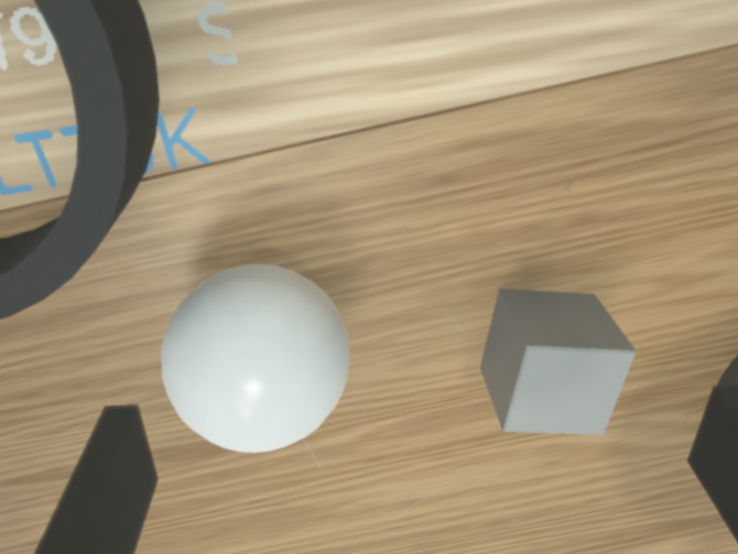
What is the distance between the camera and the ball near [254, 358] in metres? 0.114 meters
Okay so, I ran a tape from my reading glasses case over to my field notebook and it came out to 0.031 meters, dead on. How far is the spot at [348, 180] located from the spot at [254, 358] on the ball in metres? 0.046 meters
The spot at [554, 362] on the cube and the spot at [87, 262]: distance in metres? 0.108 meters
